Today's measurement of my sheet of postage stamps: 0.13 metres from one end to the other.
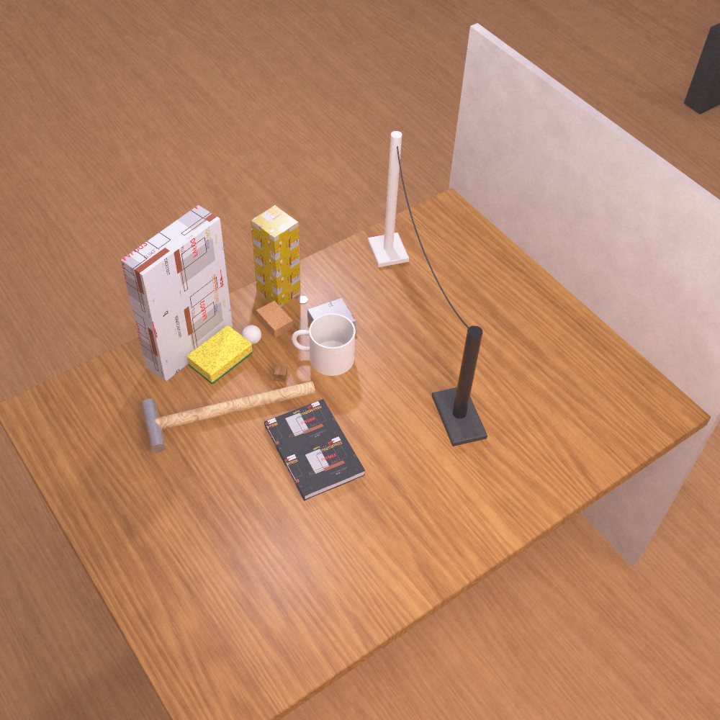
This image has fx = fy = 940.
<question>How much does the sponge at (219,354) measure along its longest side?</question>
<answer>Looks like 0.12 metres.</answer>
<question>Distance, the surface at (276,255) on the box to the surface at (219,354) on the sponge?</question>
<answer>Roughly 0.23 metres in a straight line.</answer>
